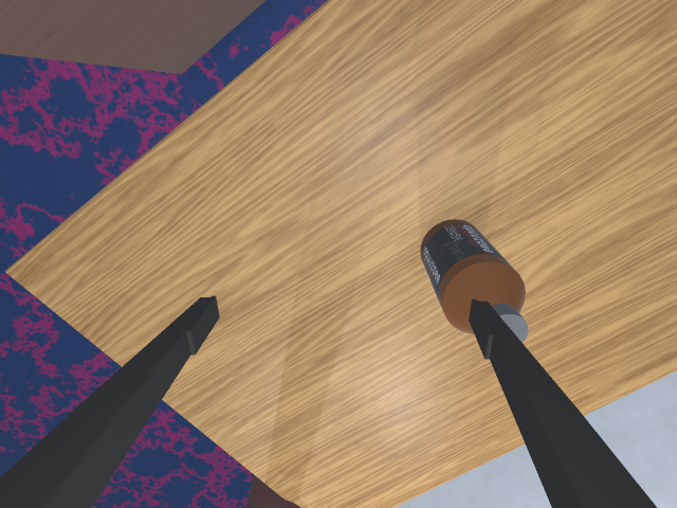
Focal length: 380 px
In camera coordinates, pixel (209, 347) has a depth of 429 mm.
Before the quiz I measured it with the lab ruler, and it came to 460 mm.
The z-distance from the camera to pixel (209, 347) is 460 mm.
